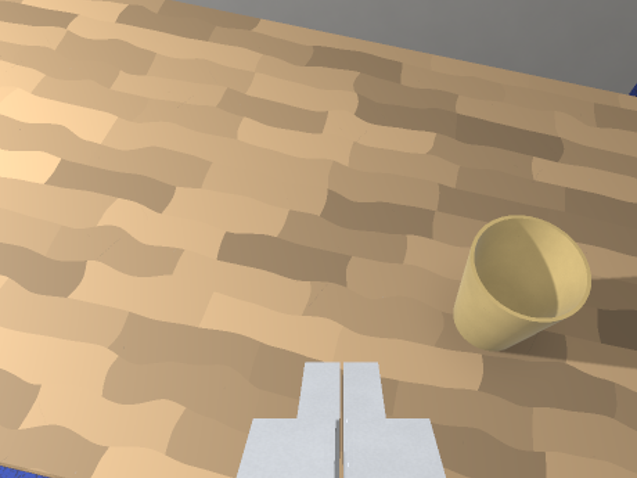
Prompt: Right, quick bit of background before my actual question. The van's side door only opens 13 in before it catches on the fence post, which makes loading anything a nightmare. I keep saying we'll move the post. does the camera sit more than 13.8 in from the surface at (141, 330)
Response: yep

